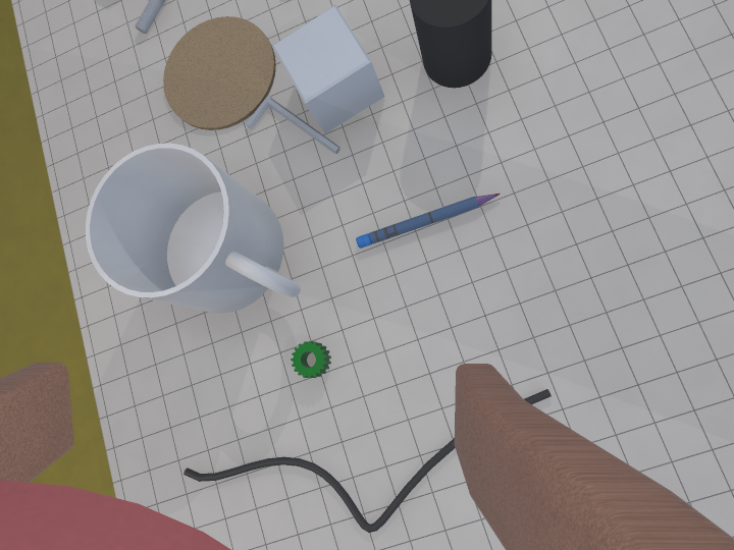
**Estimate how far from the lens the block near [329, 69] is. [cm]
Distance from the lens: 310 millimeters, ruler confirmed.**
31

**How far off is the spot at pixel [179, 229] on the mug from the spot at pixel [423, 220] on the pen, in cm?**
15.5

